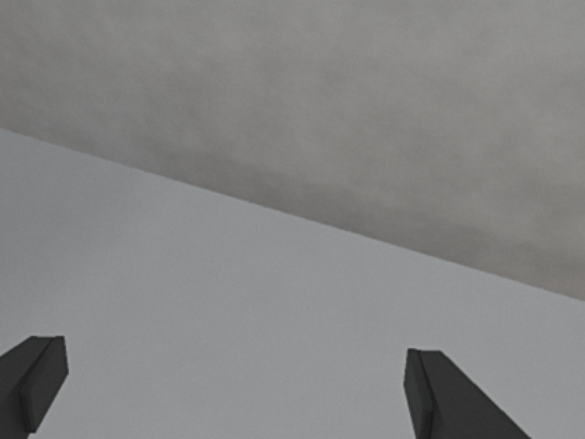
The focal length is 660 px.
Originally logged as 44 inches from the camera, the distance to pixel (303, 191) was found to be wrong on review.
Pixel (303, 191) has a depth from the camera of 28.3 inches.
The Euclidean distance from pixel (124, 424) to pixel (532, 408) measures 9 inches.
